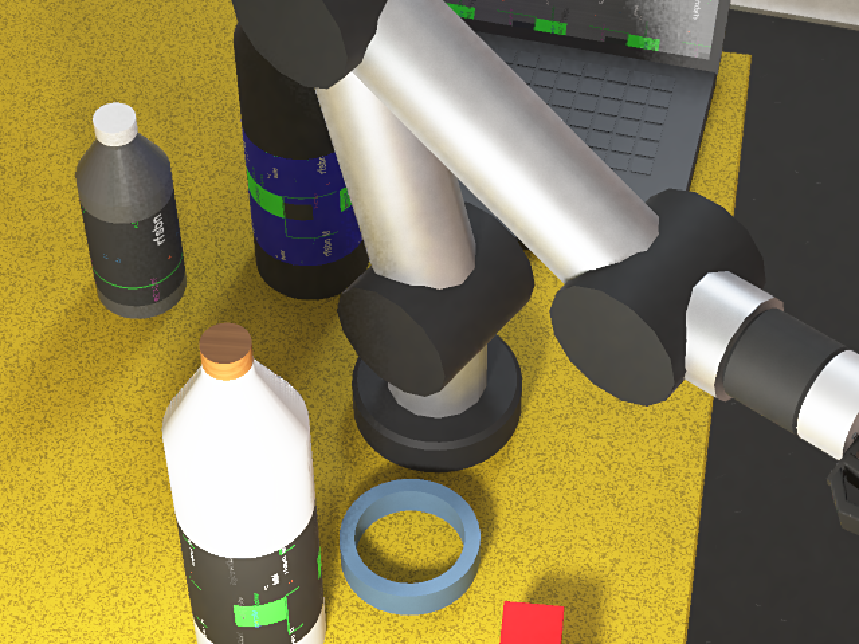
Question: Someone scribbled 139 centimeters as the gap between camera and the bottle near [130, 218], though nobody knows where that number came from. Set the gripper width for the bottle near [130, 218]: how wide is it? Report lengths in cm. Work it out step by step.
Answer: Distance: about 163.0 cm
Edges: (83, 218), (174, 203)
Span in pixels = sqrt((174 - 83)^2 + (218 - 203)^2) = 92 px
Focal length: about 2250 px
Physical span = distance * span in pixels / focal length = 163.0 * 92 / 2250 = 6.7 cm
